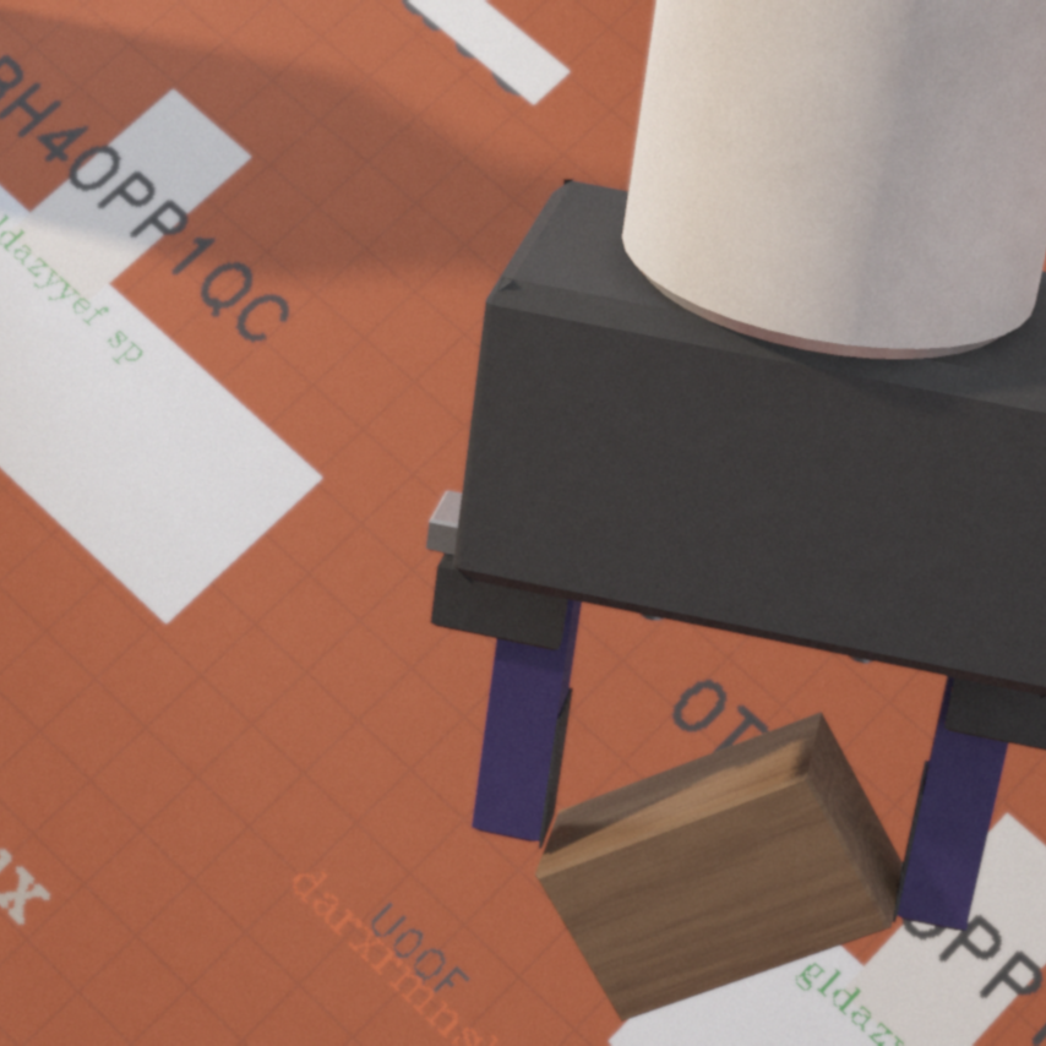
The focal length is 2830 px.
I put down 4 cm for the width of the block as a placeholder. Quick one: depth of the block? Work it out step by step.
True span ≈ 3.8 cm
Edge pixels: (679, 766), (758, 973)
Span in pixels = sqrt((758 - 679)^2 + (973 - 766)^2) = 222 px
Distance from the camera = focal length * true span / span in pixels = 2830 * 3.8 / 222 = 48.4 cm
